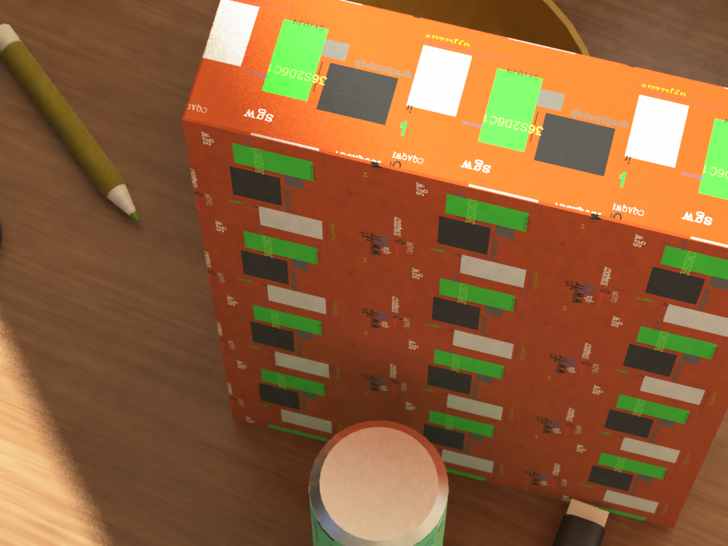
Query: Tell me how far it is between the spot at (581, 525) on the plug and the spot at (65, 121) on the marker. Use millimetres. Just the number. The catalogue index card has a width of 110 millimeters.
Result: 303
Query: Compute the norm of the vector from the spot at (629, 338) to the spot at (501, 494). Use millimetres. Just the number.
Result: 210
